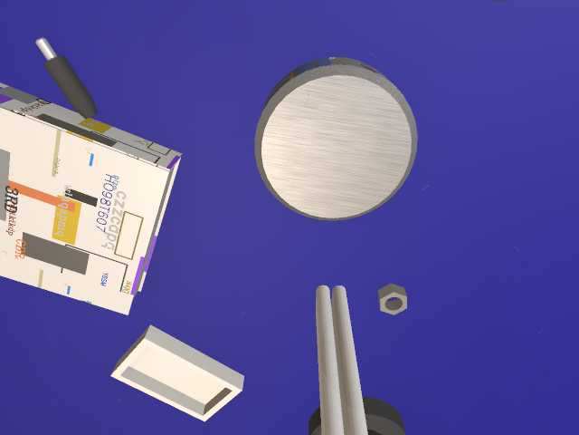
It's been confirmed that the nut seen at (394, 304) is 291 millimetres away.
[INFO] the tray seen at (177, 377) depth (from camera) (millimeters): 341
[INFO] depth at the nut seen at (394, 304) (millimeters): 291
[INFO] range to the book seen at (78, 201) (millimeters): 230
